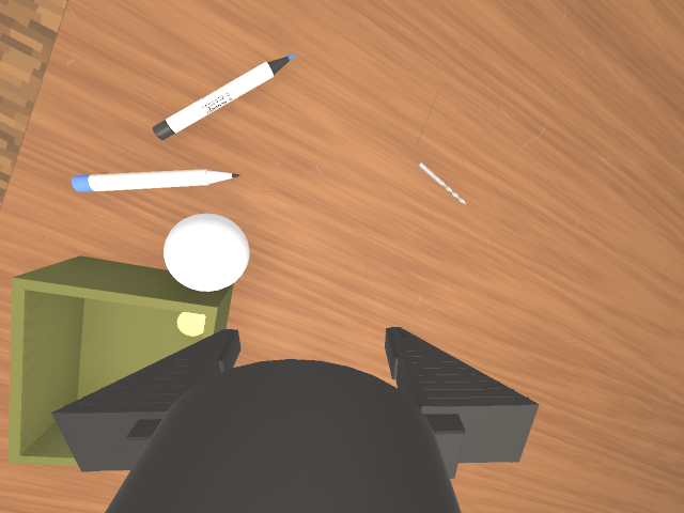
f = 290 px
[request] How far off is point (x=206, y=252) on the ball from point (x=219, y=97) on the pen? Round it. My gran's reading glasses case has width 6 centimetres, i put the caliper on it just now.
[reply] 12 centimetres
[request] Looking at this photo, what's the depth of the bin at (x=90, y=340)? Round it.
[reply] 25 centimetres
